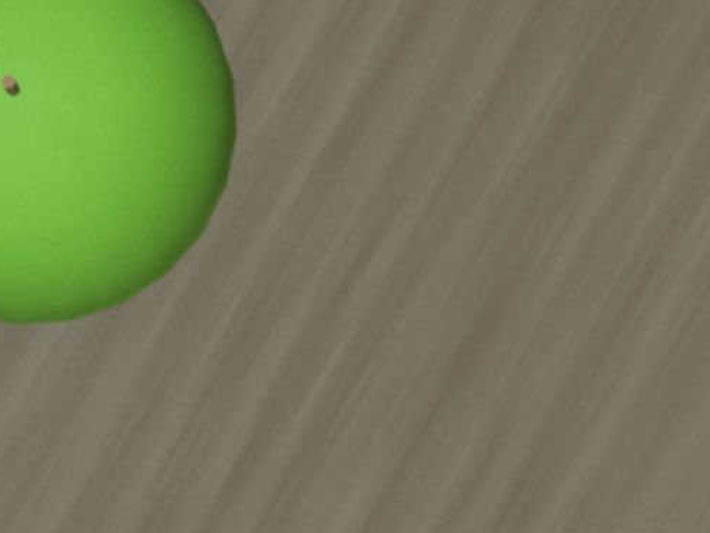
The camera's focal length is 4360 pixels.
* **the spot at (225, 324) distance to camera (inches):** 33.7
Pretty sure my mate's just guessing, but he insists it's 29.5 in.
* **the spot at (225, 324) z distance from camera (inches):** 33.7
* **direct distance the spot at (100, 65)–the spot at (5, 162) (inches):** 1
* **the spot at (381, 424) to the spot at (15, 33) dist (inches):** 4.6
